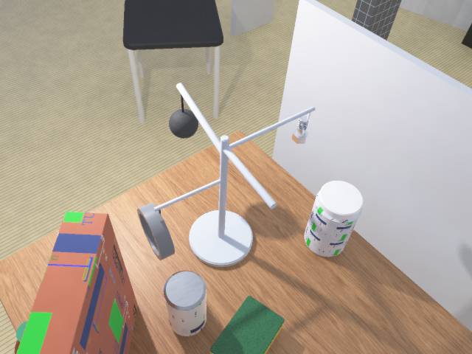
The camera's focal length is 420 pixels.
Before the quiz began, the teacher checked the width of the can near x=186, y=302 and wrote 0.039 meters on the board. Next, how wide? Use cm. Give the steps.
Actual span = 3.9 cm (your figure)
No estimate is needed, so the answer is 3.9 cm.
